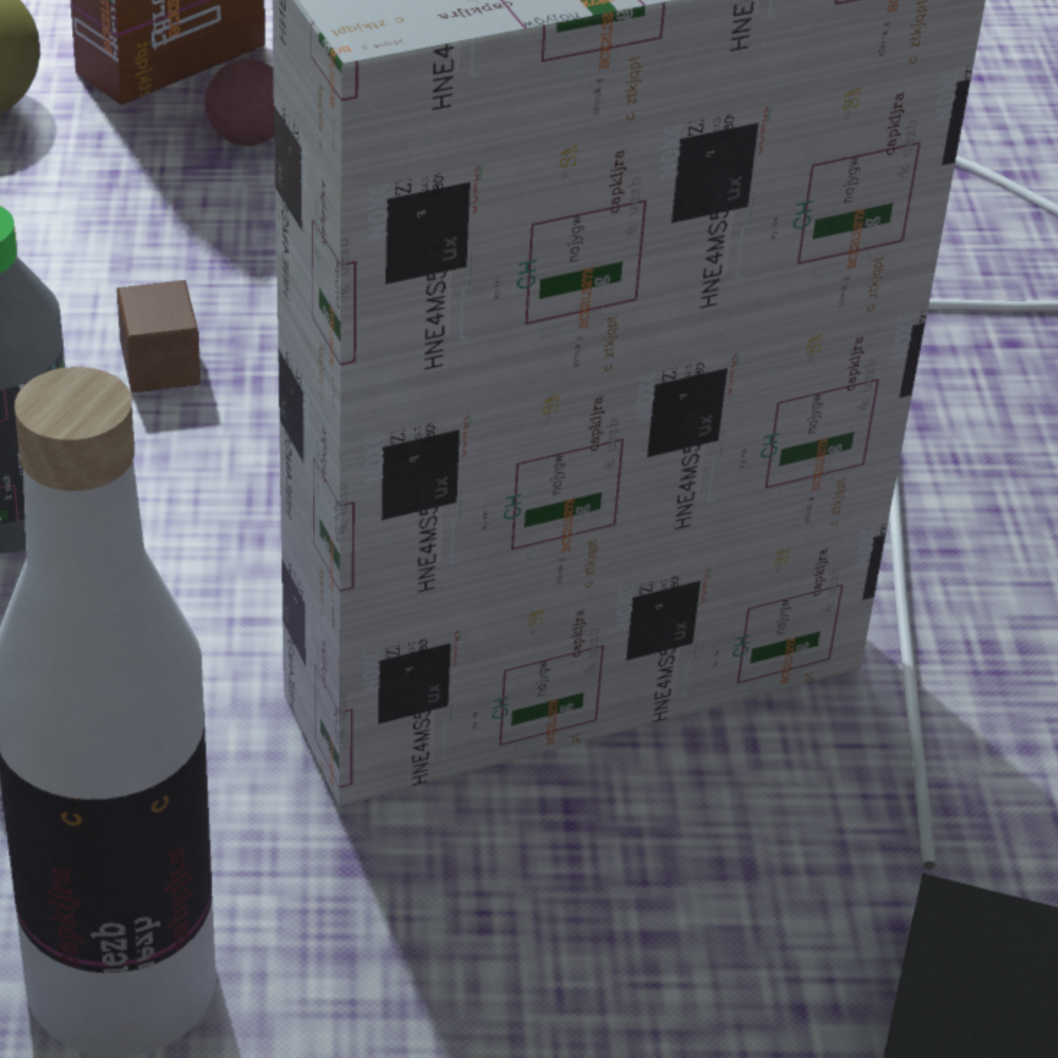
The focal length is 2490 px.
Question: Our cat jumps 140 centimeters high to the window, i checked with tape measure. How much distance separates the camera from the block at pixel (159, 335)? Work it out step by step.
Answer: Physical size ≈ 3.2 cm
Opposite edges: (120, 340), (198, 331)
Size in pixels = √((198 − 120)² + (340 − 331)²) = 79 px
Depth = focal length × physical size ÷ size in pixels = 2490 × 3.2 ÷ 79 = 100.9 cm
